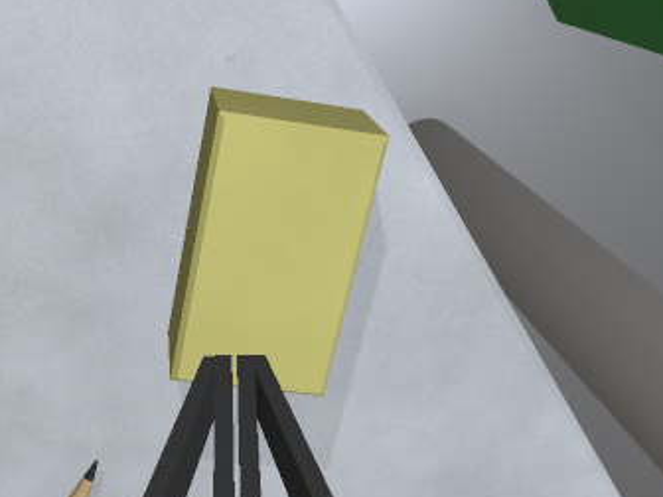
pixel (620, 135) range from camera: 44.7 inches
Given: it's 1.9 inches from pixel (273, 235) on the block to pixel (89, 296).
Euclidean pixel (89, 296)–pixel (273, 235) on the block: 1.9 inches
